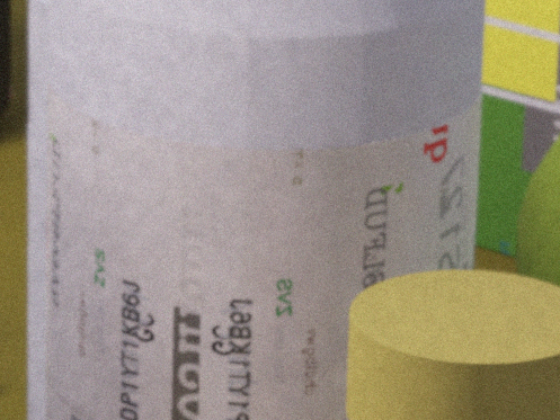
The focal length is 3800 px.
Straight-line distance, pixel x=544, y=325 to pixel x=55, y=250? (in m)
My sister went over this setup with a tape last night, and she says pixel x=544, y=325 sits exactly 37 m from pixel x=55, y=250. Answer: Roughly 0.157 m. The 37 m figure must have the wrong number or unit.
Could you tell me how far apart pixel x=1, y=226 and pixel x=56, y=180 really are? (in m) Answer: Close to 0.236 m.
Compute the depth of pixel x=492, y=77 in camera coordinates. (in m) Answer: 0.812 m from the camera.
